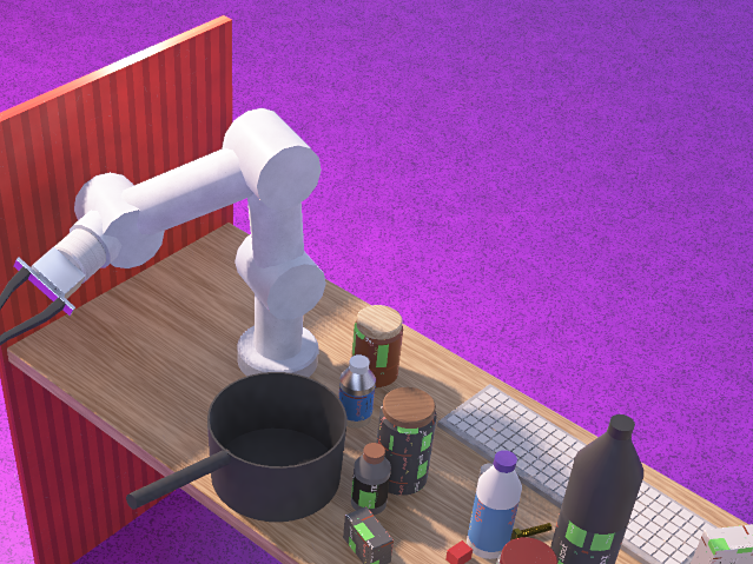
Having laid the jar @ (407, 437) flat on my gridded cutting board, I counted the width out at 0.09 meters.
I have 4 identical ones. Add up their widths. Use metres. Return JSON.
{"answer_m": 0.36}
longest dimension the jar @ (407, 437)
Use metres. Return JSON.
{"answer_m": 0.19}
